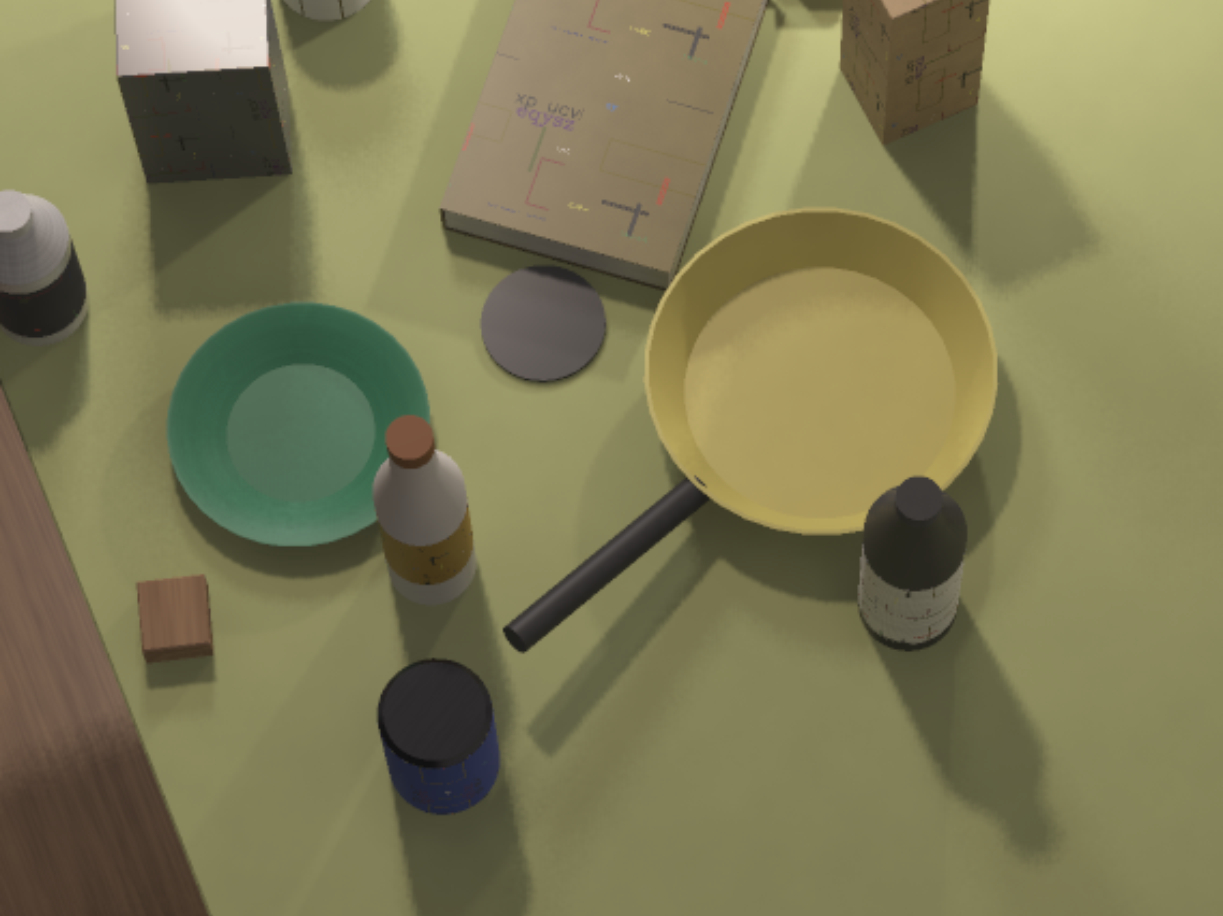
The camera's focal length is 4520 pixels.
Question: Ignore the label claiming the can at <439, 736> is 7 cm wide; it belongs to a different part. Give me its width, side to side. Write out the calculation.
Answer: Depth: about 289.1 cm
Opposite edges: (384, 745), (494, 727)
Apparent size = sqrt((494 - 384)^2 + (745 - 727)^2) = 111 px
Actual size = depth * apparent size / focal length = 289.1 * 111 / 4520 = 7.1 cm
